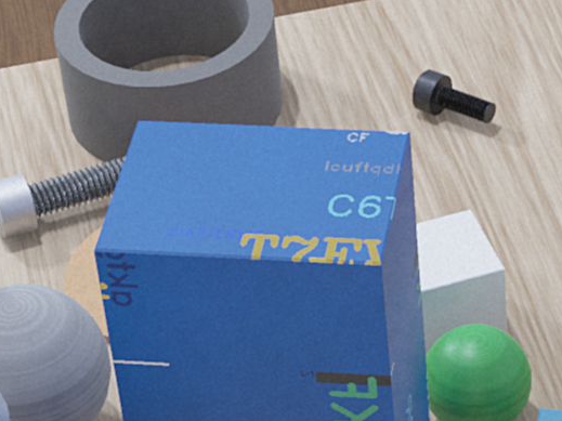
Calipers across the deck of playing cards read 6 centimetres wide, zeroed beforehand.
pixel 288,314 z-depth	86.5 centimetres.
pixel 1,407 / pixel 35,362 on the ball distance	10.9 centimetres.
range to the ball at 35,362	99.6 centimetres.
